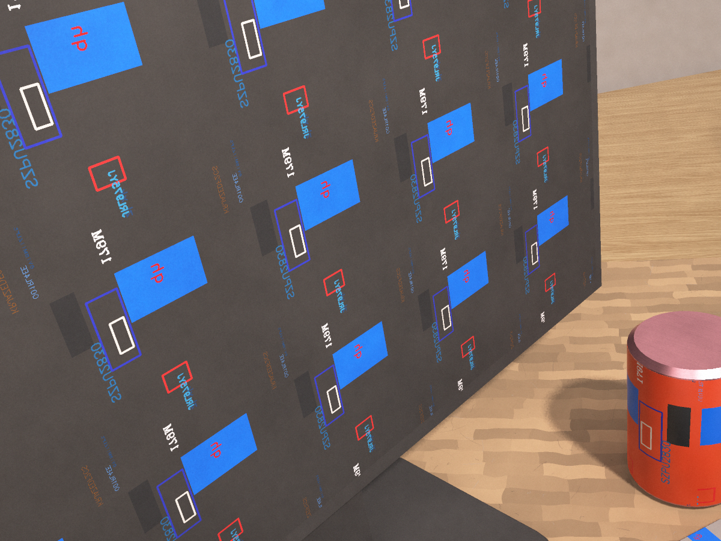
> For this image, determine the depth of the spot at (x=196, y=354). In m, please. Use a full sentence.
Along the camera's viewing axis, the spot at (x=196, y=354) is 0.326 metres out.
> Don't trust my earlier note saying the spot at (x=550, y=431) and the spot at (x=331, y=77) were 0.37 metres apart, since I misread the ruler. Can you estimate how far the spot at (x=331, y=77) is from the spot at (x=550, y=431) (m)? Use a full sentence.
As the crow flies, the spot at (x=550, y=431) to the spot at (x=331, y=77) is 0.349 metres.
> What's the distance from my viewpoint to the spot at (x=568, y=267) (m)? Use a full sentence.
The depth at the spot at (x=568, y=267) is 0.54 metres.
